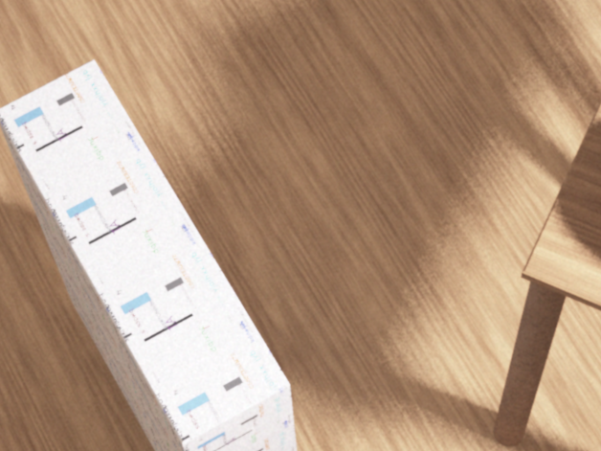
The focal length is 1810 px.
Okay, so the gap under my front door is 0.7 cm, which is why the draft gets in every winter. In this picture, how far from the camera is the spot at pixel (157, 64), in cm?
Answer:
117.7
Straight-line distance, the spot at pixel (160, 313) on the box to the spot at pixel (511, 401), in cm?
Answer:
25.3
